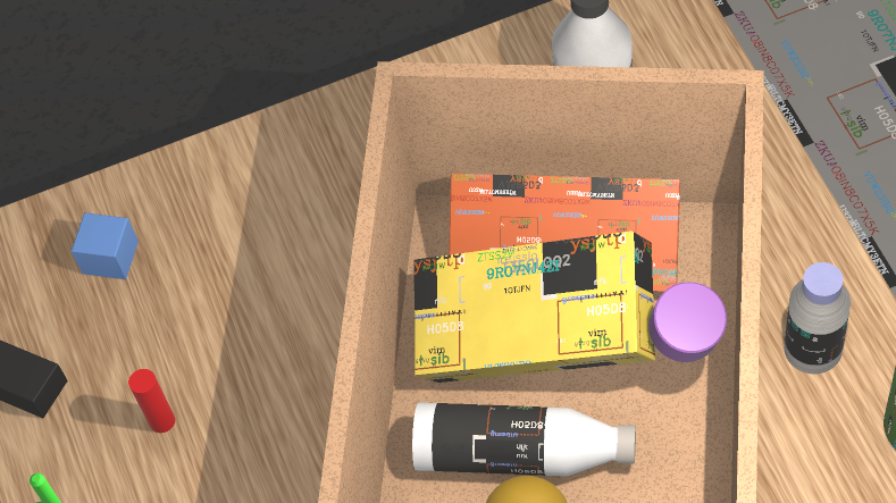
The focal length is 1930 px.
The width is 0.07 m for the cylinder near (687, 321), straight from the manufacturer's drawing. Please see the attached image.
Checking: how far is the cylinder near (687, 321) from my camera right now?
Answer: Depth: 1.89 m.
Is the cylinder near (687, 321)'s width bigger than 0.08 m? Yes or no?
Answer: No
